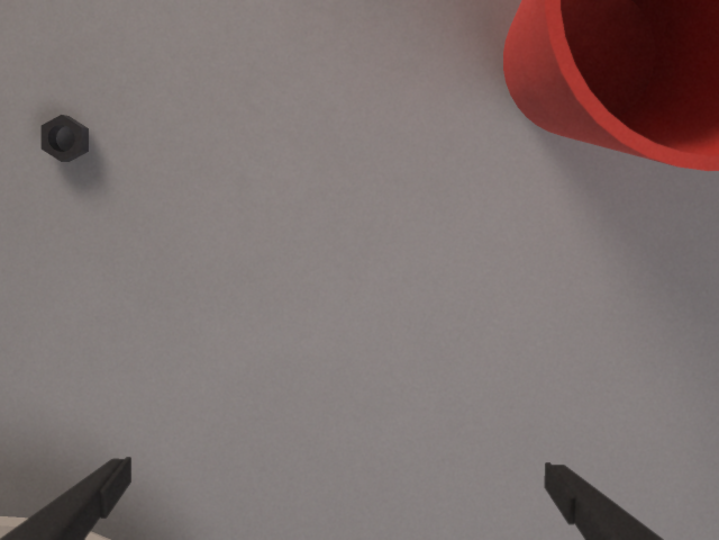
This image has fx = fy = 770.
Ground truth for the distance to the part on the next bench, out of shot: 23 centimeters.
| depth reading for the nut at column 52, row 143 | 24.2 centimeters |
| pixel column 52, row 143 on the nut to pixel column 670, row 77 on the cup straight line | 19.1 centimeters |
